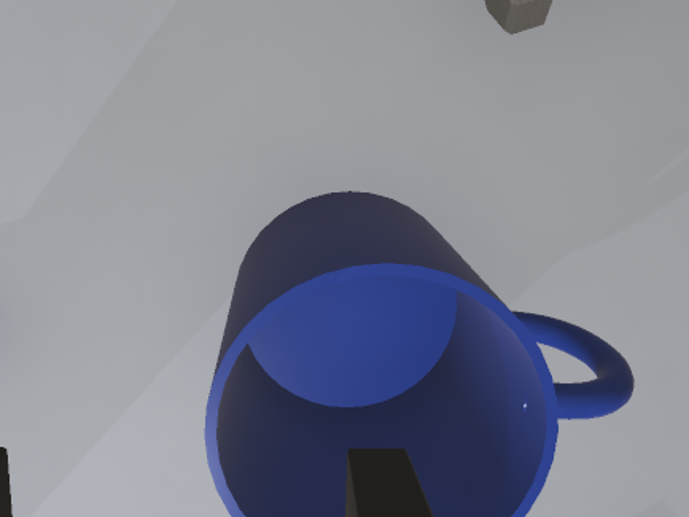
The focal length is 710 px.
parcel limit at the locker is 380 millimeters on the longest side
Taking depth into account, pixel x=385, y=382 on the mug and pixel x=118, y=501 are 122 millimeters apart.
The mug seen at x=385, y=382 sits 285 millimeters from the camera.
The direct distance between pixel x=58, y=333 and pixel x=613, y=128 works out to 227 millimeters.
